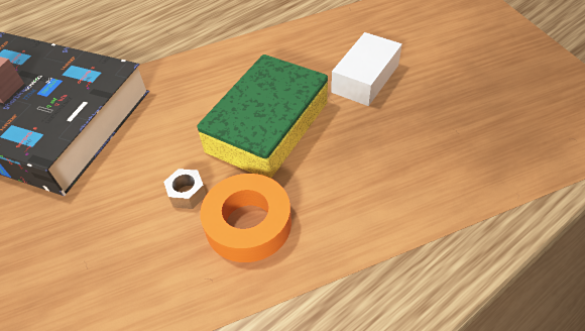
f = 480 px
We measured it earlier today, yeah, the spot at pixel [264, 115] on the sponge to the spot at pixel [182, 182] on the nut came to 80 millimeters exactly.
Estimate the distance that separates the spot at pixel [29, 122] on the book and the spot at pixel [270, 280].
226 millimeters
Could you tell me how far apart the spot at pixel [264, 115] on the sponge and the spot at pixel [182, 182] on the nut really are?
Based on your figure, 80 millimeters.
